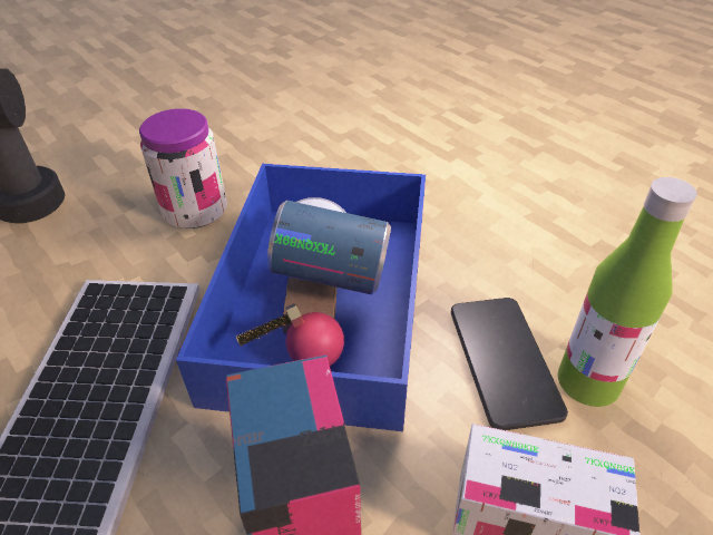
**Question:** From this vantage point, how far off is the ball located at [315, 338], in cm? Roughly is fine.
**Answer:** about 55 centimetres

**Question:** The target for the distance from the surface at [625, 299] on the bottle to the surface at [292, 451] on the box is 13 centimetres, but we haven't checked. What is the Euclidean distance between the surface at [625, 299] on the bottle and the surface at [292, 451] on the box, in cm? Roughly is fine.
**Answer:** about 29 centimetres

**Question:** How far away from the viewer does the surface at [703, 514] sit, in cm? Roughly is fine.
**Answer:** about 48 centimetres

